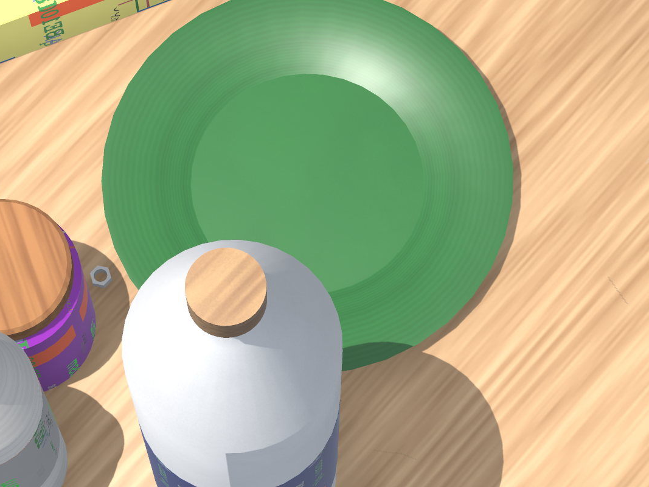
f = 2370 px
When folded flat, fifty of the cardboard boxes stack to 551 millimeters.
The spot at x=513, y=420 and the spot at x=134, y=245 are 208 millimeters apart.
